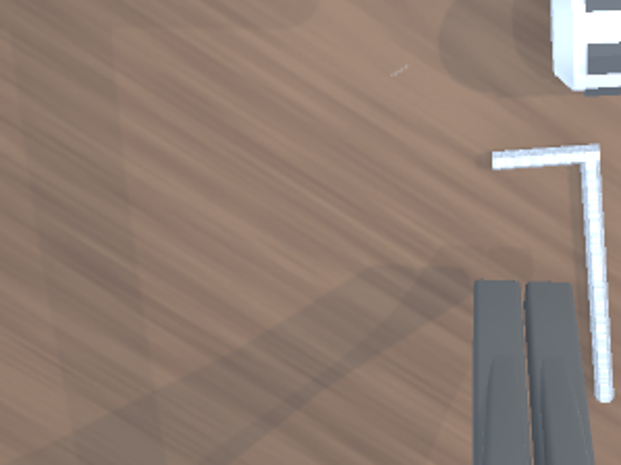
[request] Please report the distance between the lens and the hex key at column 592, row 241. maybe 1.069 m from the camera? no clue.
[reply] About 0.155 m
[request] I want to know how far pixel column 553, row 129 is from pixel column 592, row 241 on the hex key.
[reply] About 0.023 m
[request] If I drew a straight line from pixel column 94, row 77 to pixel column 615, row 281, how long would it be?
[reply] About 0.112 m
